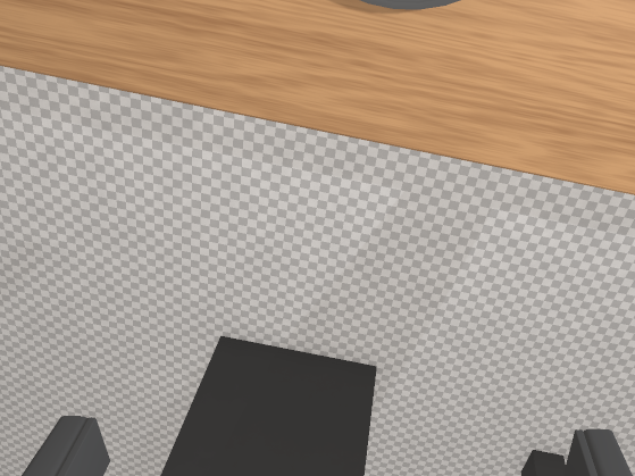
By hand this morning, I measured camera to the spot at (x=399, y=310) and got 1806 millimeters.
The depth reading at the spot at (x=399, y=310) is 1806 millimeters.
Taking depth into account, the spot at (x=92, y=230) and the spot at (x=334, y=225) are 711 millimeters apart.
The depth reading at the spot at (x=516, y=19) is 340 millimeters.
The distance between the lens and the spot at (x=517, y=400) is 1938 millimeters.
